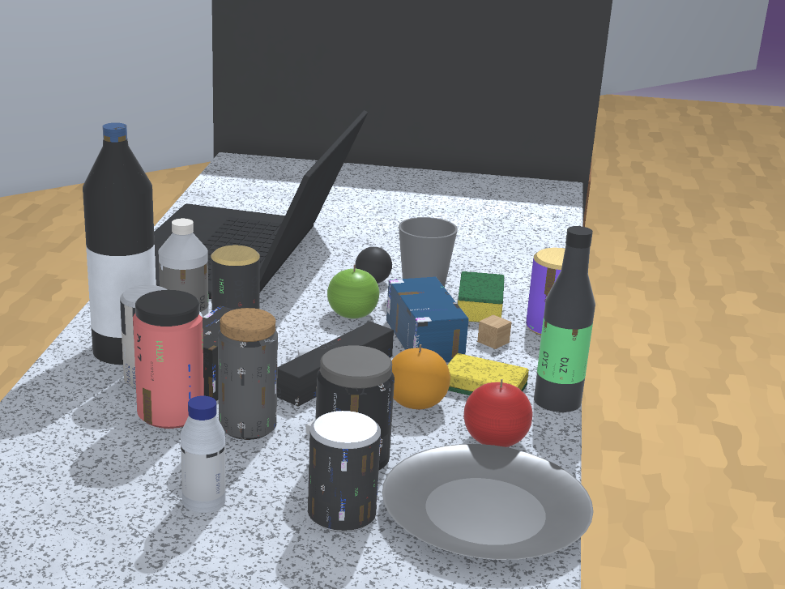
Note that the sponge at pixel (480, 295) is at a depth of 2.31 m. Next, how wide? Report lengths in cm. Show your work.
Distance from the camera: about 231.0 cm (from the question)
Endpoints: (459, 295), (502, 299)
Apparent size = sqrt((502 - 459)^2 + (299 - 295)^2) = 43 px
Focal length: about 1240 px
Actual size = distance from the camera * apparent size / focal length = 231.0 * 43 / 1240 = 8.0 cm
